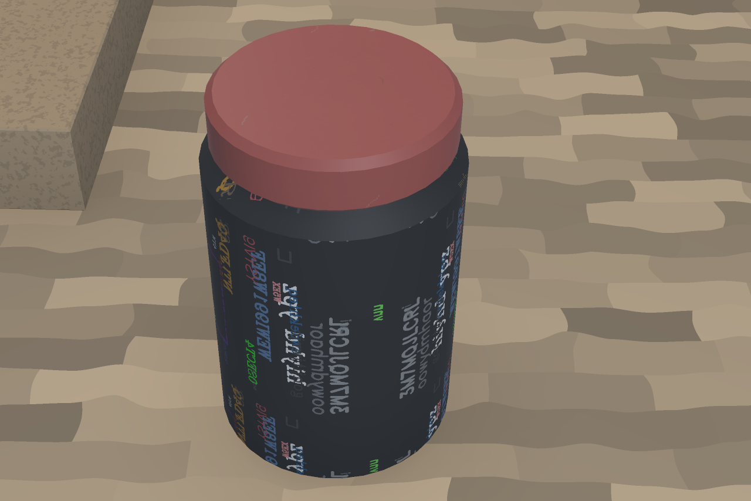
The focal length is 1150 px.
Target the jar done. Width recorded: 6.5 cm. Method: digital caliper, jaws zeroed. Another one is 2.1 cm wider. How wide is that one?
That comes to 8.6 cm.

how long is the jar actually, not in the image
Along its longest axis, the jar measures 12.4 cm.

